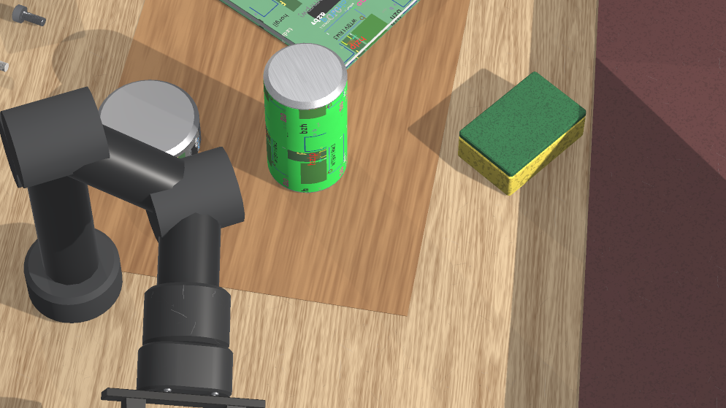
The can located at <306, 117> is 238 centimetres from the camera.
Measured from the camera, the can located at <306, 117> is 238 centimetres away.
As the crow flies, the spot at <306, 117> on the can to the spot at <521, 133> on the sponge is 27 centimetres.
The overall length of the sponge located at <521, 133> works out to 14 centimetres.
